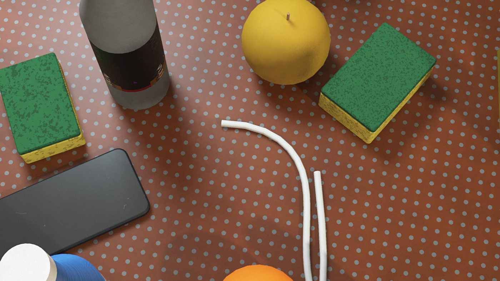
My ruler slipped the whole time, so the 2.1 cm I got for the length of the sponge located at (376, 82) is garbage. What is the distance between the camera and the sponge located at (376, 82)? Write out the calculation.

True size ≈ 10.3 cm
Endpoints: (340, 122), (412, 41)
Size in pixels = √((412 − 340)² + (122 − 41)²) = 108 px
Focal length ≈ 760 px
Depth = focal length × true size / size in pixels = 760 × 10.3 / 108 = 72.5 cm
